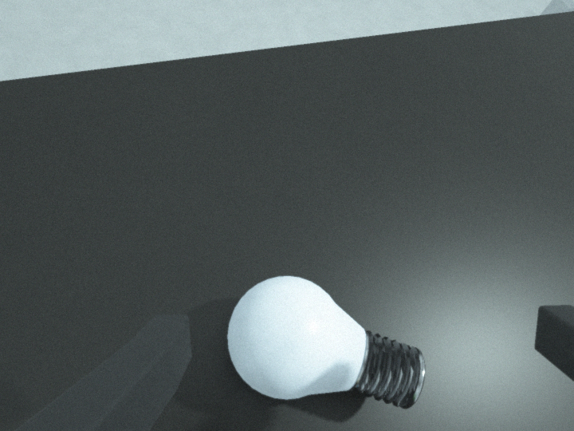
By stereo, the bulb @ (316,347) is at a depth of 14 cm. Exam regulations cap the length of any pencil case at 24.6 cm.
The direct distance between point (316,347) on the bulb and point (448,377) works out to 9 cm.
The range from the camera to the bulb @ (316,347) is 14 cm.
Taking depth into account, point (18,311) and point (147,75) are 15.3 cm apart.
